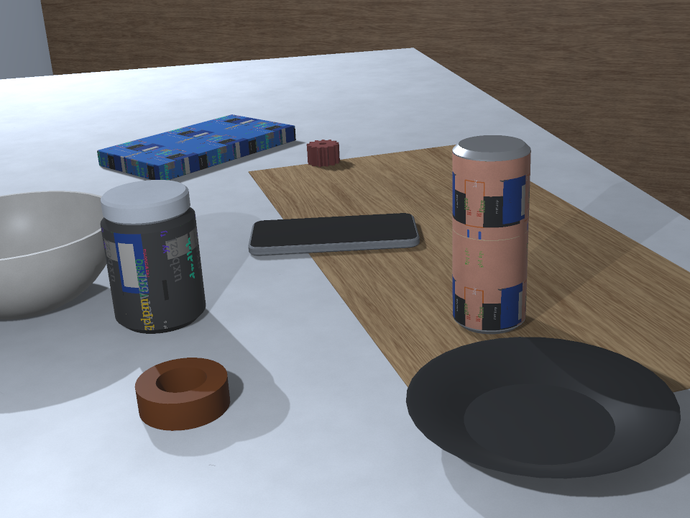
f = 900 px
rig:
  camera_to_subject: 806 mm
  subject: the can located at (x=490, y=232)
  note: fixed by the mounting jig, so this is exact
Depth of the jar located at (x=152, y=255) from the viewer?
849 mm

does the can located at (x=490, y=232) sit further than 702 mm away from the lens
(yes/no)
yes

